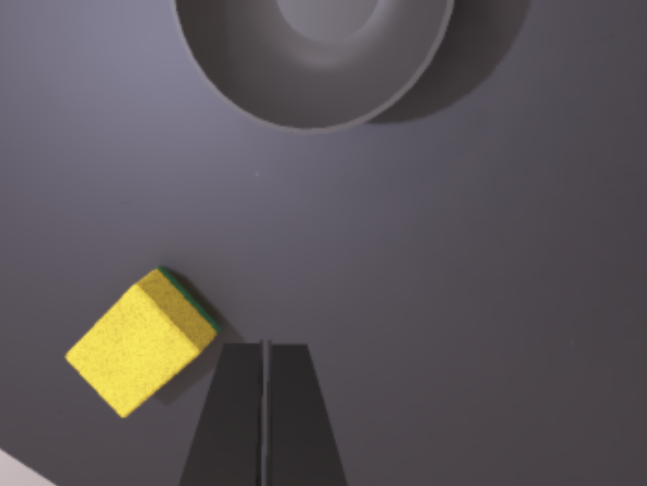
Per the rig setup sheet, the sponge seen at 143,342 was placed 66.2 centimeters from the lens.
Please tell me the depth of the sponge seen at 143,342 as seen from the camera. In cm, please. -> 66.2 centimeters
